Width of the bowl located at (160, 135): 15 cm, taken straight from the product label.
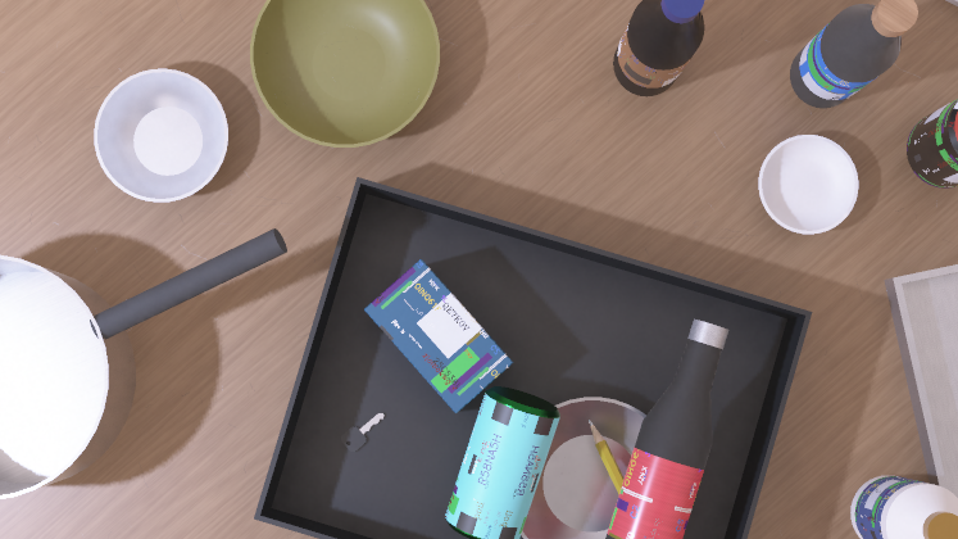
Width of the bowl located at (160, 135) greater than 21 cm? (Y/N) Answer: N
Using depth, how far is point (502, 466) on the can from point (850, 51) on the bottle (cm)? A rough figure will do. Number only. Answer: 56
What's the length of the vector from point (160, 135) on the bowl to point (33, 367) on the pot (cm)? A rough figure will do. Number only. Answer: 30
